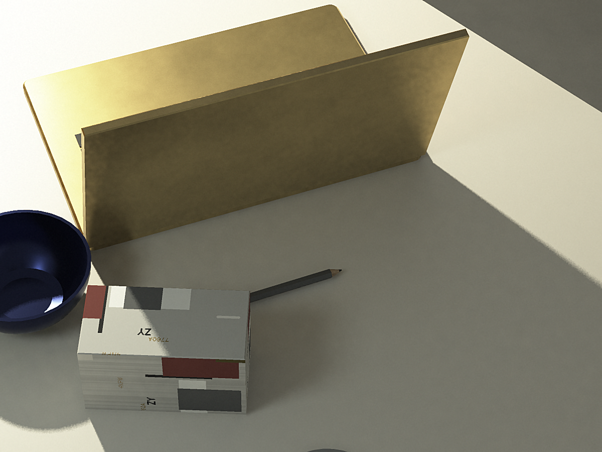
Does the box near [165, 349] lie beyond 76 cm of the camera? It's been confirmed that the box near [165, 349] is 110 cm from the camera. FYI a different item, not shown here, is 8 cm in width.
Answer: Yes
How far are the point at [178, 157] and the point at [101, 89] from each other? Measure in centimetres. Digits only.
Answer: 22
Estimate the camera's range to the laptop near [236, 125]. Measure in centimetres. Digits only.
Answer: 114
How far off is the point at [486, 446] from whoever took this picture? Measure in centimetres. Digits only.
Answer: 113
